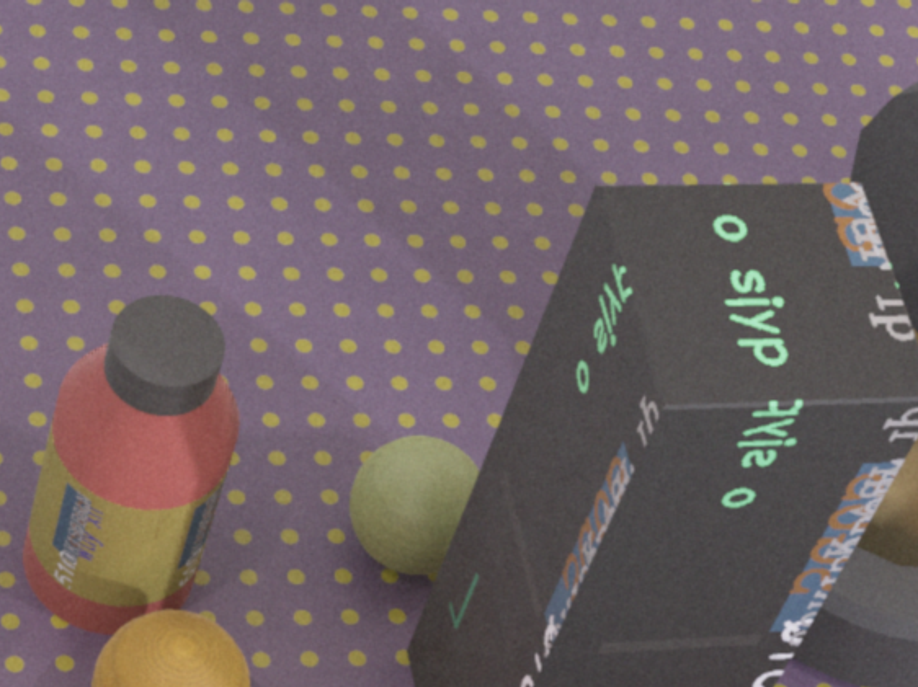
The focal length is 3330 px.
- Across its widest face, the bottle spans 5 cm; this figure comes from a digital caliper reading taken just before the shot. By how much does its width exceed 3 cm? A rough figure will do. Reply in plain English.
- That would be 2 cm.
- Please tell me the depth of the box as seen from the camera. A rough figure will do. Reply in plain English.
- The box has a depth from the camera of 81 cm.
